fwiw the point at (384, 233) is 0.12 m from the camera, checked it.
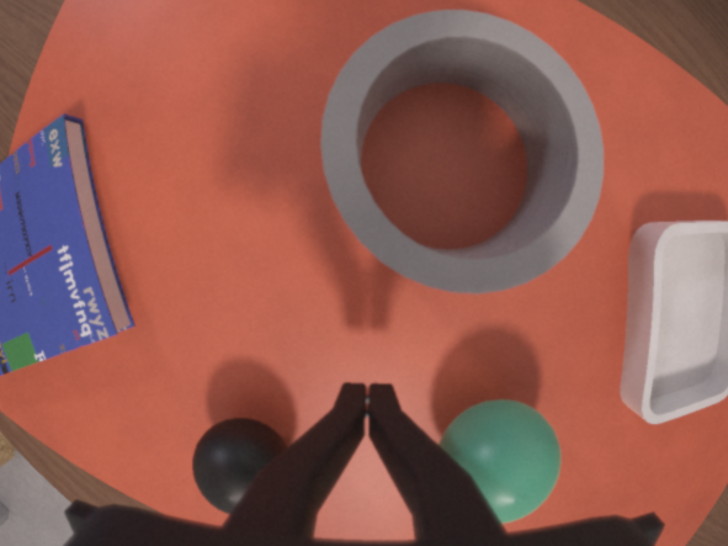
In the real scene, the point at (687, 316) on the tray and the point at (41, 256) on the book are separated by 0.35 m, point to point.
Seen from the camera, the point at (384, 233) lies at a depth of 0.12 m.
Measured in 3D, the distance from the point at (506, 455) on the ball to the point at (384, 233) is 0.09 m.
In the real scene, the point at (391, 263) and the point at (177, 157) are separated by 0.12 m, point to point.
